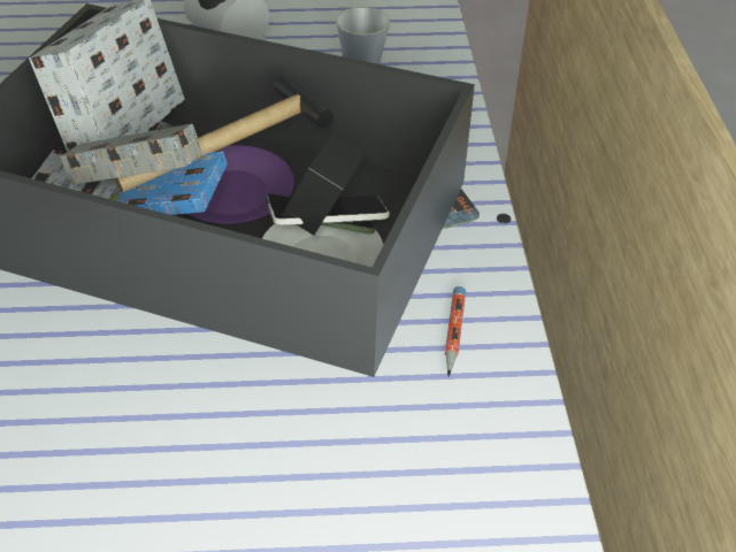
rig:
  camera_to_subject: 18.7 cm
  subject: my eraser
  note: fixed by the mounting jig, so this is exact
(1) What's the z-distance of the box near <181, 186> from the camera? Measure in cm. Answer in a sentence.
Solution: It's about 130.1 cm away.
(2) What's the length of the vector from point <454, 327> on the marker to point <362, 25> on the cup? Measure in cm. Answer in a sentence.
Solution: I'd say 67.6 cm.
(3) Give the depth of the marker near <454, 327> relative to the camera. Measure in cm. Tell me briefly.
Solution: Looks like 130.4 cm.
